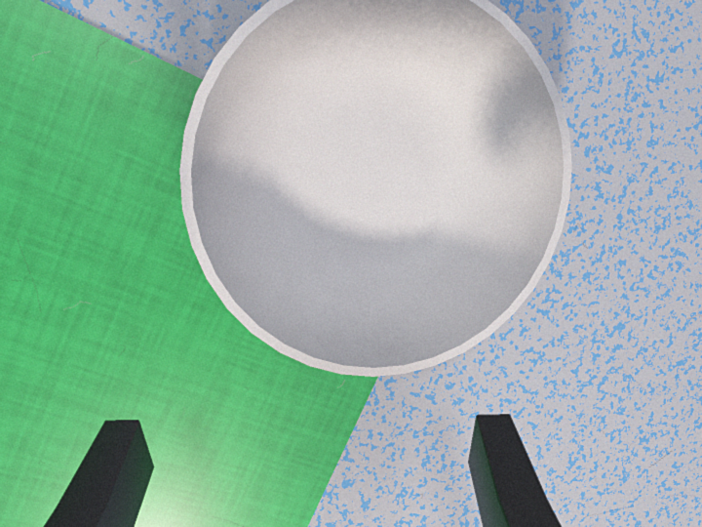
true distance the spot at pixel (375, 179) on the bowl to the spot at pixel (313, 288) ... 4.6 centimeters
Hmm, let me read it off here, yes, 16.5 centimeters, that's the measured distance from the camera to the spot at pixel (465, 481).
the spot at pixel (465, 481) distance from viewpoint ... 16.5 centimeters
